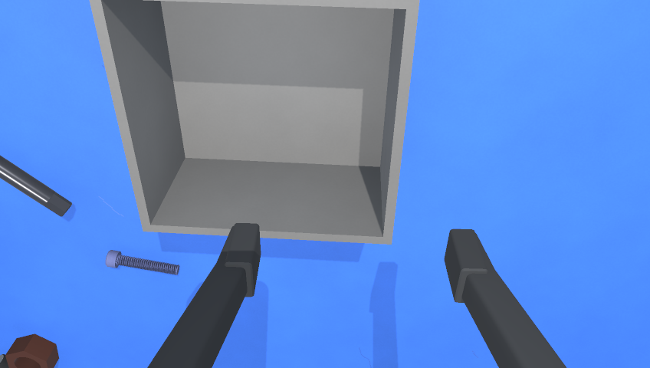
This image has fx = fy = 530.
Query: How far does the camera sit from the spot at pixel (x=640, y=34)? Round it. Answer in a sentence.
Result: It's about 21 cm away.
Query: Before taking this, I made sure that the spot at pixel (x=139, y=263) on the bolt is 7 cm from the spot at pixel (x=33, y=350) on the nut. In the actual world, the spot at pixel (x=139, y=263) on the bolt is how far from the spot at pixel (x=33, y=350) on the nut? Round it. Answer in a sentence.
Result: It comes to 7 cm.
